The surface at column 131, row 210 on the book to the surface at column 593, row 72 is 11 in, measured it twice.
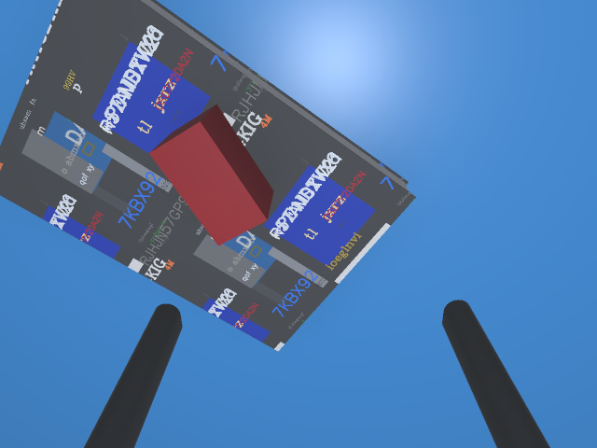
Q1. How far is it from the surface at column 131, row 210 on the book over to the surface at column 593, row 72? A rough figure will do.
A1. 11 in

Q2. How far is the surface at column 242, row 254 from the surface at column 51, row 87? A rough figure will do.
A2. 6 in

